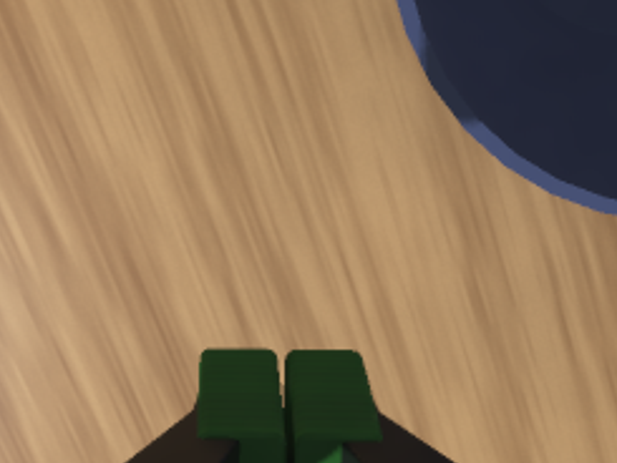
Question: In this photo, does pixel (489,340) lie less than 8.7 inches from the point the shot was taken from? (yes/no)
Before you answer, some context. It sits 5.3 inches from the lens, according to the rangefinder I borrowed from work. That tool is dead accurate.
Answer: Yes

